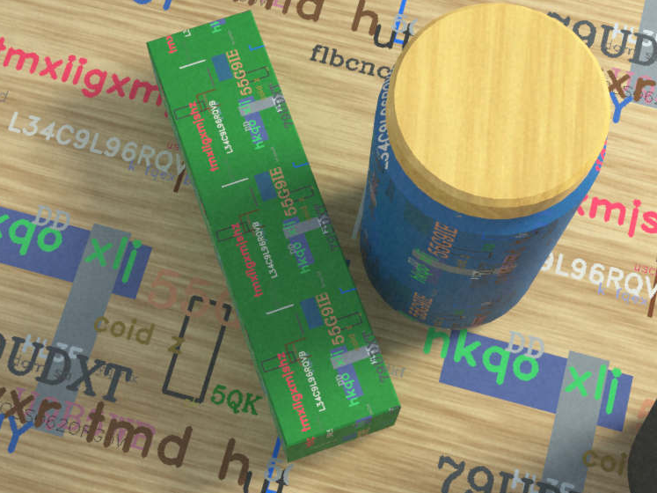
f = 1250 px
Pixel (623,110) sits 55.5 cm from the camera.
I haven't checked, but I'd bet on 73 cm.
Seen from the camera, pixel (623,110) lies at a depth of 55.5 cm.
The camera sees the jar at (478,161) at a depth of 38.5 cm.
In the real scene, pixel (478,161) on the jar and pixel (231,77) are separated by 15.8 cm, point to point.
